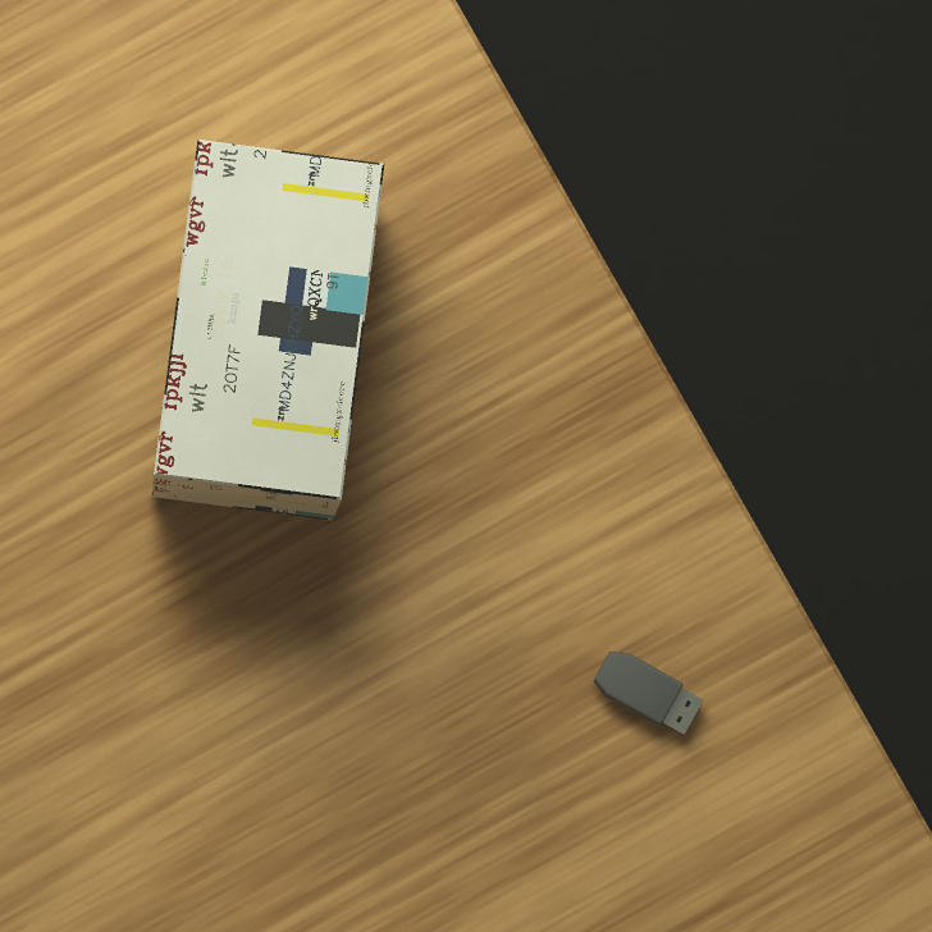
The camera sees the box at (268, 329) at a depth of 187 centimetres.
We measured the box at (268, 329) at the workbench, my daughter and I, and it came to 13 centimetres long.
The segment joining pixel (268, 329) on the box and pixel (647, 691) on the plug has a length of 20 centimetres.
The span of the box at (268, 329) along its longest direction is 13 centimetres.
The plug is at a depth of 200 centimetres.
